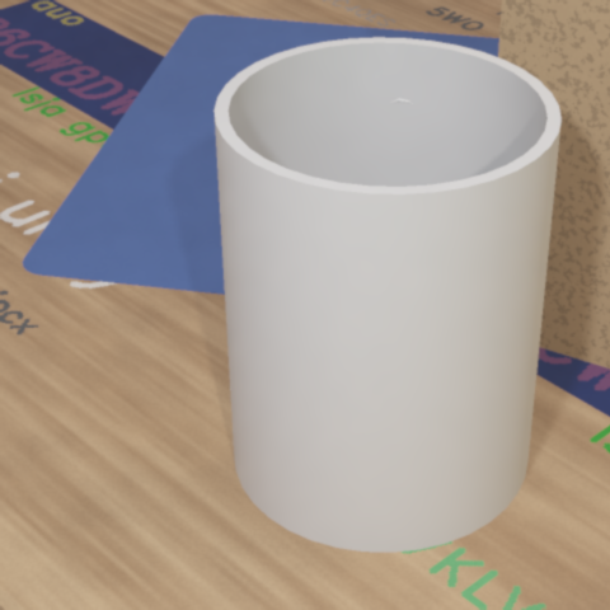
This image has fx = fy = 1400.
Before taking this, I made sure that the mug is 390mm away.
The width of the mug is 97mm.
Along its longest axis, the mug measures 165mm.
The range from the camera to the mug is 390mm.
